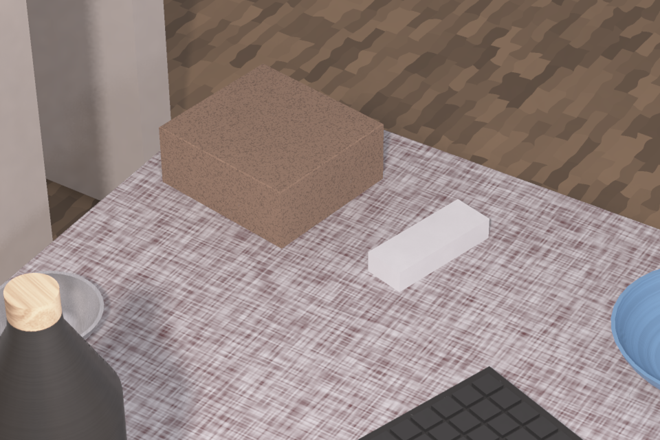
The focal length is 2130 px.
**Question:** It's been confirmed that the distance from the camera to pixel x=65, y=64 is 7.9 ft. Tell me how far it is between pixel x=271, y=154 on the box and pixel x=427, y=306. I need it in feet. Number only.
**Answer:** 0.5

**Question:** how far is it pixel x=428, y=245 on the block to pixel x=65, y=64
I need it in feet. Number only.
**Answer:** 3.4

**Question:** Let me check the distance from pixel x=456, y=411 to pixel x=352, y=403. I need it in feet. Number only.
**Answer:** 0.2

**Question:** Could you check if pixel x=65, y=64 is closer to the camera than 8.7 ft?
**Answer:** yes

